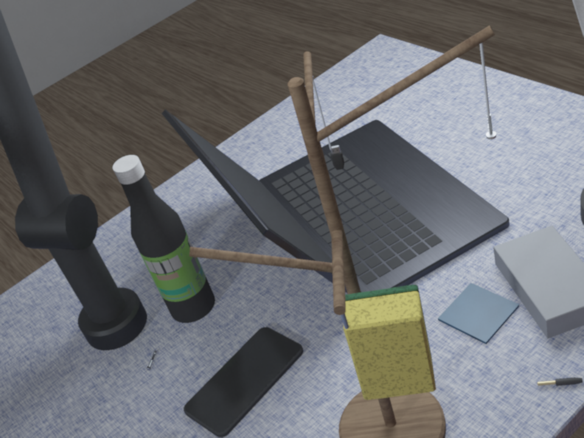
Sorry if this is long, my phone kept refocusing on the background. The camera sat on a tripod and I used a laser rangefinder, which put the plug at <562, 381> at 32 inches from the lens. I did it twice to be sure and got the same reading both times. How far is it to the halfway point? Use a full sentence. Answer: It works out to 16 inches.
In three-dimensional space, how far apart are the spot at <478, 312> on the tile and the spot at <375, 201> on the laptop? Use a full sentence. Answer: The distance from the spot at <478, 312> on the tile to the spot at <375, 201> on the laptop is 9.4 inches.
